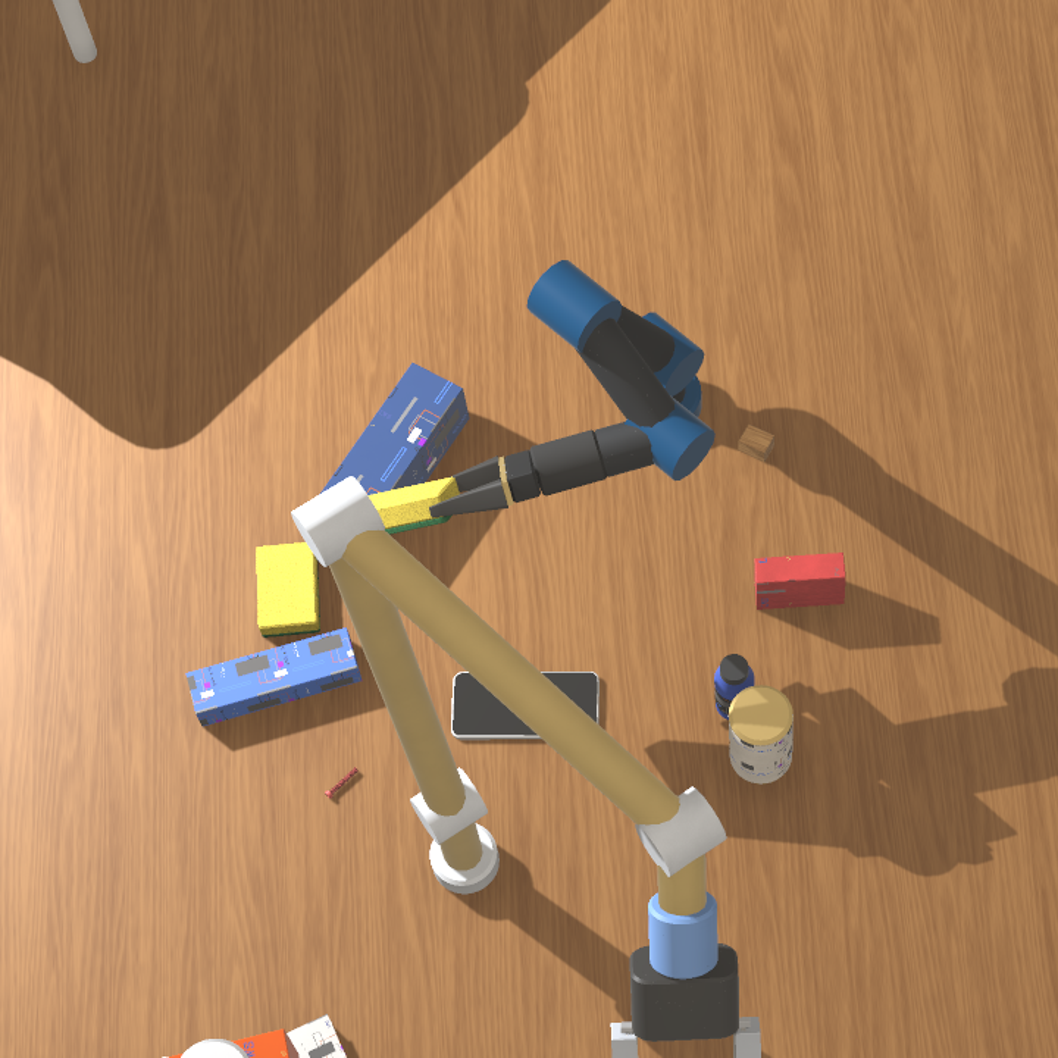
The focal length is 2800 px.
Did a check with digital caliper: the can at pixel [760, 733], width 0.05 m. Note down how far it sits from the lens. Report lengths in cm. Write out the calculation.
Physical size = 5.0 cm (as stated)
Edge pixels: (729, 734), (792, 734)
Size in the image = 792 - 729 = 63 px
Depth = focal length · physical size / size in the image = 2800 · 5.0 / 63 = 222.2 cm
